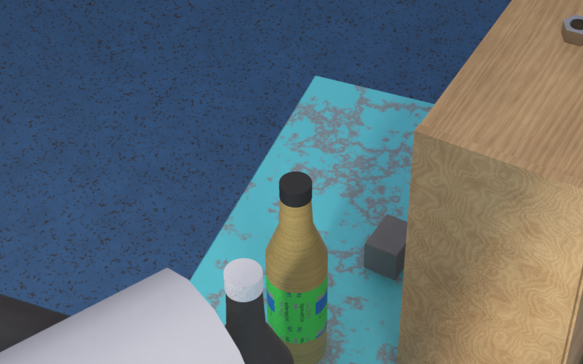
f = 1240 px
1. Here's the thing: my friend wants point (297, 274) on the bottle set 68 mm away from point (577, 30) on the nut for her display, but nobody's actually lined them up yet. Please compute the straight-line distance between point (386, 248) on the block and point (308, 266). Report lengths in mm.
Estimated: 185 mm.
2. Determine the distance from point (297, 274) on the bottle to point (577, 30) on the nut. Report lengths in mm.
Approximately 337 mm.
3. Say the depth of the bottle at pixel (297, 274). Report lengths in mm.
About 1161 mm from the camera.
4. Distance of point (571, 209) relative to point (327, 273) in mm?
289 mm or so.
